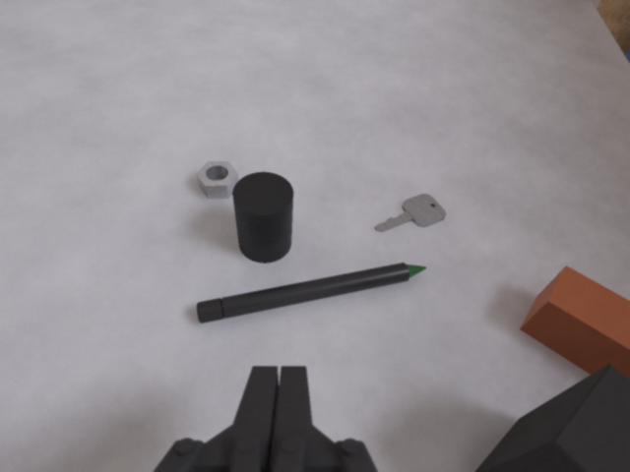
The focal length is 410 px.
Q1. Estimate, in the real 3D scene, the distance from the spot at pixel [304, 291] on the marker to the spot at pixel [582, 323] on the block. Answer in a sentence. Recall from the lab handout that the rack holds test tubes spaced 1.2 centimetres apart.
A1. The distance from the spot at pixel [304, 291] on the marker to the spot at pixel [582, 323] on the block is 14.9 centimetres.

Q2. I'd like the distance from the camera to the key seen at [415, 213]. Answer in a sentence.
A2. The camera is separated from the key seen at [415, 213] by 29.8 centimetres.

